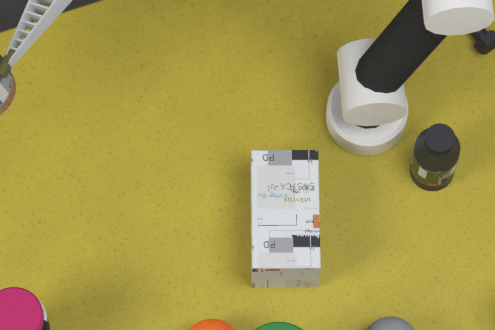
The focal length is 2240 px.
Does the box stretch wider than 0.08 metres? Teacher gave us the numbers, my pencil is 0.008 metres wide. No.
